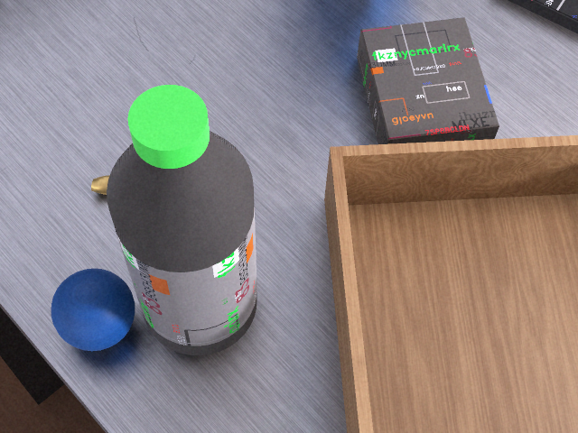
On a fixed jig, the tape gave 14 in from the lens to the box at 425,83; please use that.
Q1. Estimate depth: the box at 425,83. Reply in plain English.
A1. 14 in.

